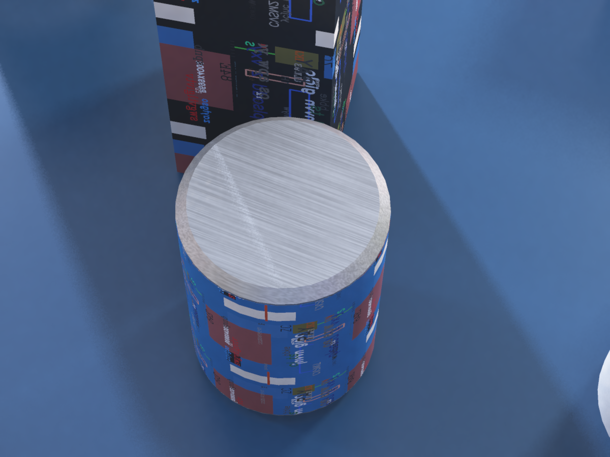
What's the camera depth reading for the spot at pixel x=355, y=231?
47 centimetres
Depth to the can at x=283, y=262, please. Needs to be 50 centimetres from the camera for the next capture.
46.4 centimetres
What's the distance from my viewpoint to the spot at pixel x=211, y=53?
52.4 centimetres
